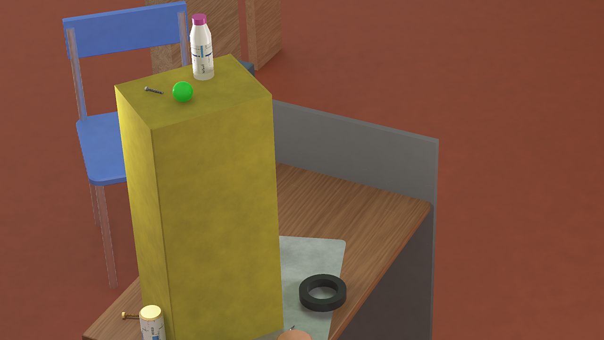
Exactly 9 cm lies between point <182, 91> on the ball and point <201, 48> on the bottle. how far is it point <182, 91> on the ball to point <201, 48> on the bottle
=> 9 cm
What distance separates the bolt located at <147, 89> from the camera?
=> 207 cm
